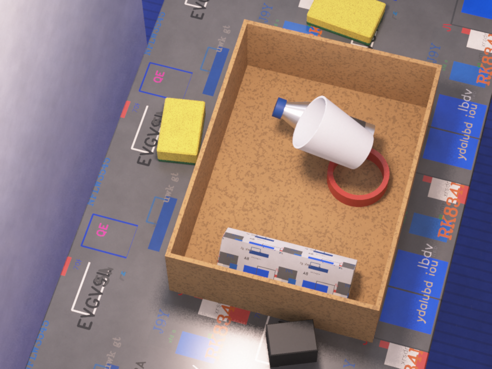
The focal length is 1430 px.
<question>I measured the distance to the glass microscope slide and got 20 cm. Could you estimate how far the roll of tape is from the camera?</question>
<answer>about 210 cm</answer>
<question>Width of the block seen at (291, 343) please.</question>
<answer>about 7 cm</answer>
